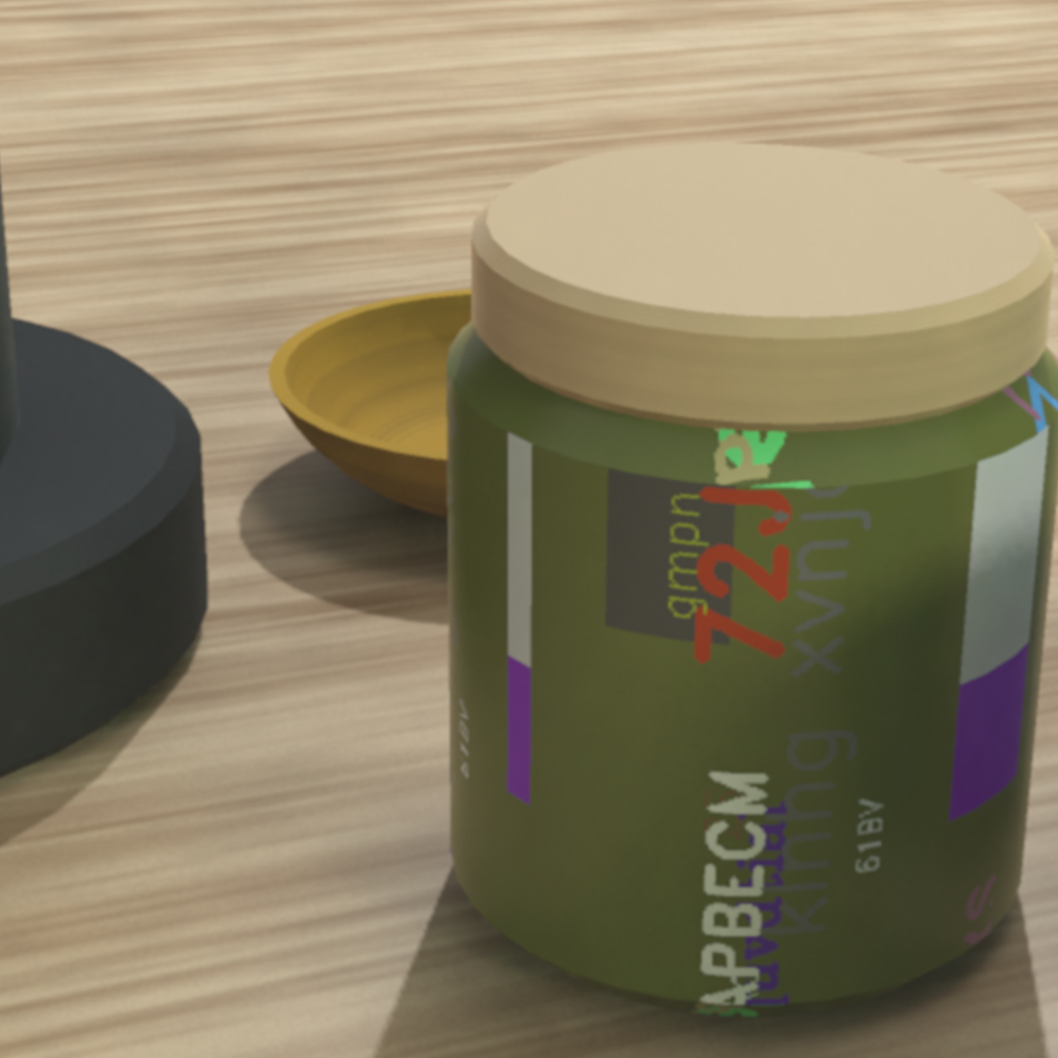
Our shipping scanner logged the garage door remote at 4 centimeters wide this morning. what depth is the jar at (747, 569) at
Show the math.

True size ≈ 8.0 cm
Edge pixels: (448, 579), (1048, 579)
Apparent size = 1048 - 448 = 600 px
Focal length ≈ 2690 px
Depth = focal length * true size / apparent size = 2690 * 8.0 / 600 = 35.9 cm
